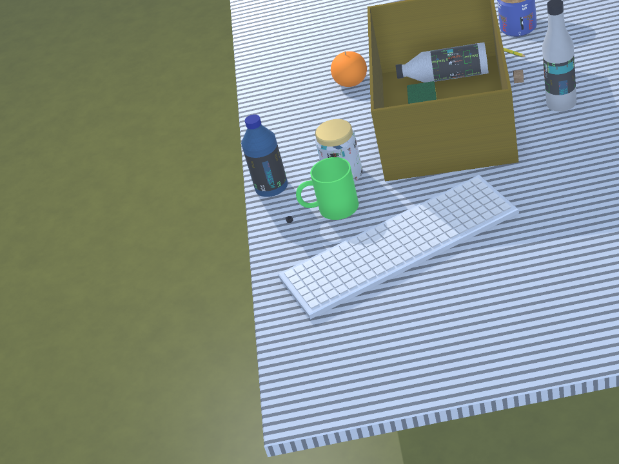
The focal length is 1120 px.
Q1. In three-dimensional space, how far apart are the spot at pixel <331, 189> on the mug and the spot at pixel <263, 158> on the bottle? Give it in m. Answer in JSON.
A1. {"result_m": 0.17}

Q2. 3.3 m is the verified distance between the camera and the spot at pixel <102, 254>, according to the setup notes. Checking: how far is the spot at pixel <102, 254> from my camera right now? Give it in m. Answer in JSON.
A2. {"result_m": 3.3}

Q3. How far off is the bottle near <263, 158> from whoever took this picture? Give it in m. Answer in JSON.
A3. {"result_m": 2.15}

